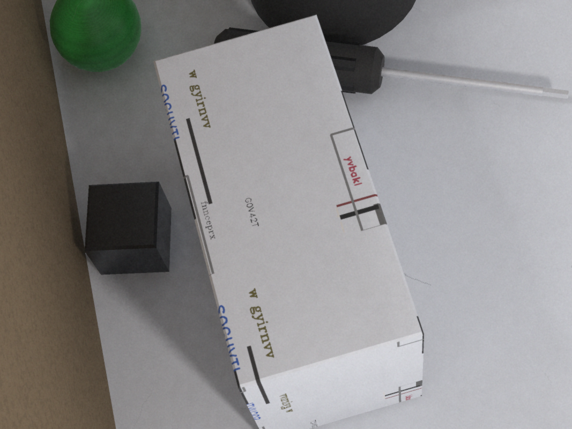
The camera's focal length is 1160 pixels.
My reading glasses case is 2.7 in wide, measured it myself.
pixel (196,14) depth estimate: 19.7 in
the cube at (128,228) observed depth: 17 in
